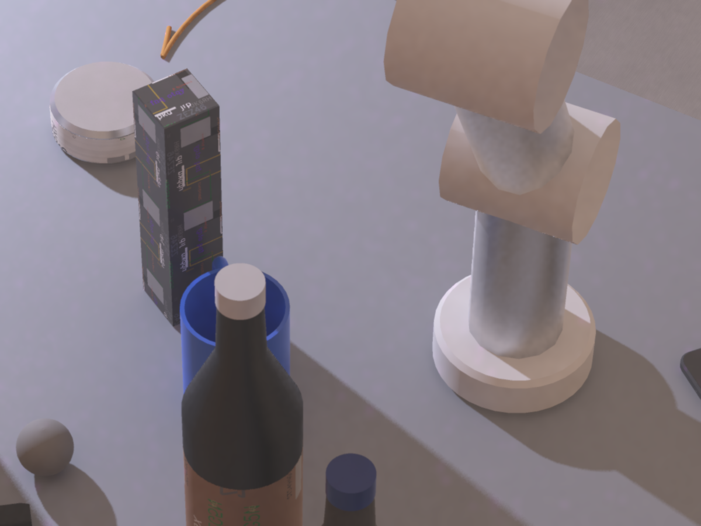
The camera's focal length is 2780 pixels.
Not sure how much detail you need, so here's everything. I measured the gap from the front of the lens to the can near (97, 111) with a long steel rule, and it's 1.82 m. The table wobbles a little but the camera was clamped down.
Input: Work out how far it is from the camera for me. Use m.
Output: 1.82 m
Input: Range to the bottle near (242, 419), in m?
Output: about 1.45 m
